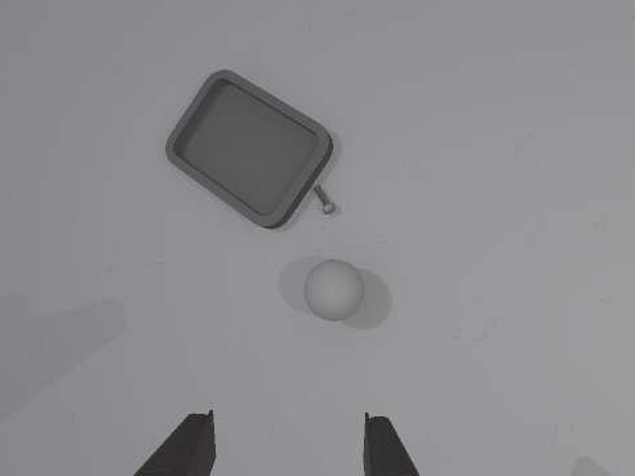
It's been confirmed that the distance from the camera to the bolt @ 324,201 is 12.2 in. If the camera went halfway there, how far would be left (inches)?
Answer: It works out to 6.1 in.
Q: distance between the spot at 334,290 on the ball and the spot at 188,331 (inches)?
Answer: 5.5 in
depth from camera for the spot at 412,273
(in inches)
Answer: That's 11.4 in.
